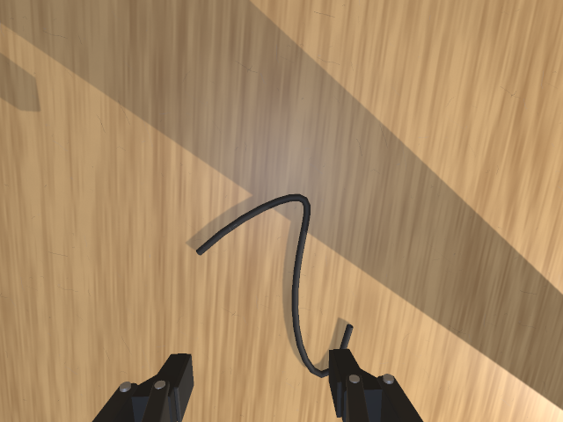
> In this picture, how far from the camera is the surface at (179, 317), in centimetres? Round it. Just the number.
28
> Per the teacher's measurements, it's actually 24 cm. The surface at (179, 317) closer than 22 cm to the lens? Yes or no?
no
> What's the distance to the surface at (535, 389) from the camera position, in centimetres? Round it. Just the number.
25
